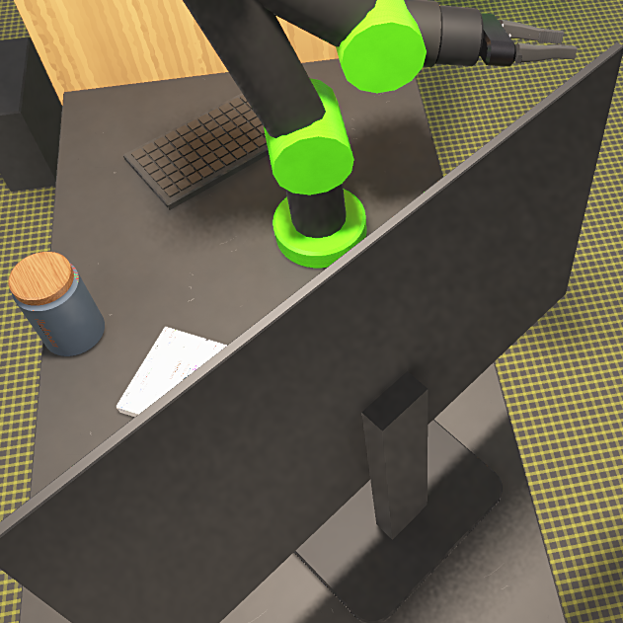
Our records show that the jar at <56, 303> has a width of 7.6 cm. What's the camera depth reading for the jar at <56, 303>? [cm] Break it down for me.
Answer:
True size = 7.6 cm (as stated)
Edges: (29, 322), (84, 284)
Size in pixels = sqrt((84 - 29)^2 + (322 - 284)^2) = 67 px
Focal length: about 840 px
Distance from the camera = focal length * true size / size in pixels = 840 * 7.6 / 67 = 95.3 cm
